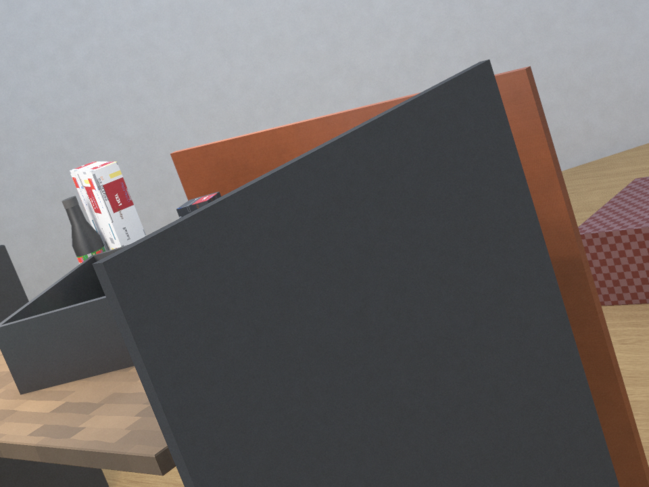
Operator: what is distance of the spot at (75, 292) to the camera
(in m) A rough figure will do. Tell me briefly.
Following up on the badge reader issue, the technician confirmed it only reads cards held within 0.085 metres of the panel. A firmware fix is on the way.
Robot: Around 1.9 metres.
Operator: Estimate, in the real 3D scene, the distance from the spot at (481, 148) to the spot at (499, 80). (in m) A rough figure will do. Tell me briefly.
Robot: Just about 0.3 metres.
